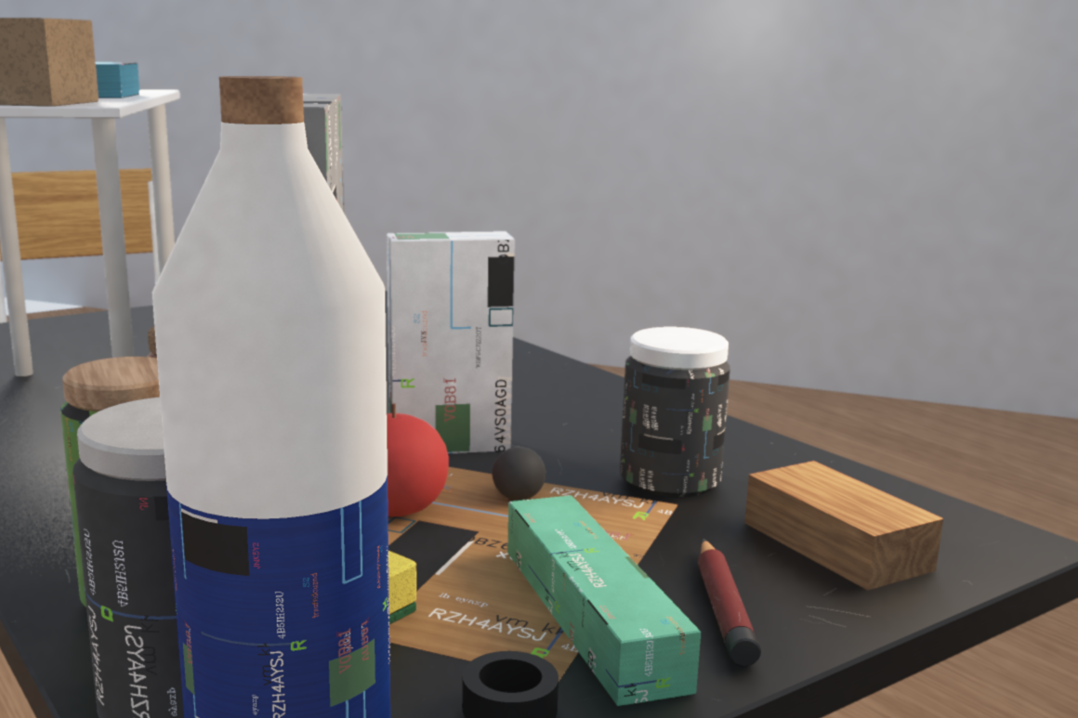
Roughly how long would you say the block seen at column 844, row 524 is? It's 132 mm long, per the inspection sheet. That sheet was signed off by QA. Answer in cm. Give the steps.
Actual size = 13.2 cm, as given
There's nothing to calculate: the length is 13.2 cm.
